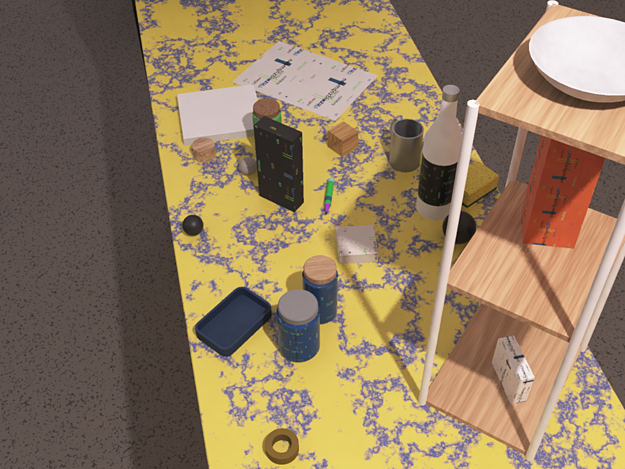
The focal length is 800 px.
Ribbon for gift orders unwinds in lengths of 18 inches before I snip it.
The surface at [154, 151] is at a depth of 125.4 inches.
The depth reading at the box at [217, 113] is 73 inches.
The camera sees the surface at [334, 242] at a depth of 63 inches.
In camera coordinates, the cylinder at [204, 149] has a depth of 69 inches.
